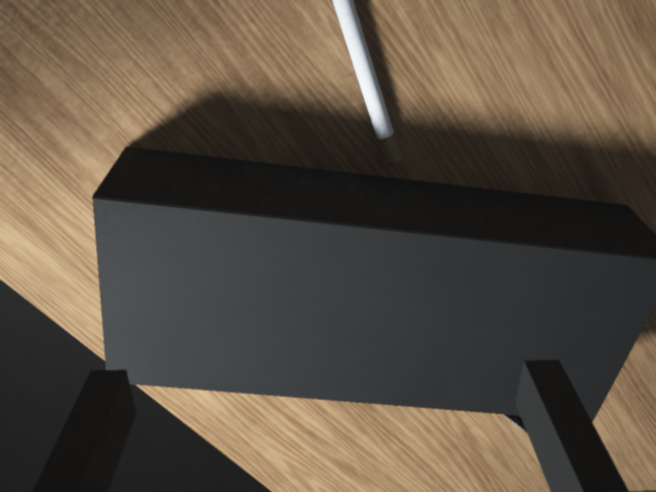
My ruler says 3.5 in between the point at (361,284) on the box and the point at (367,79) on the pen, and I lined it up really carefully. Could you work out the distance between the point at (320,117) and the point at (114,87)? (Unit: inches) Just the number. 3.6
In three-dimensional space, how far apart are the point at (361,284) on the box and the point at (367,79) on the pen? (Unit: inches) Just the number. 3.5
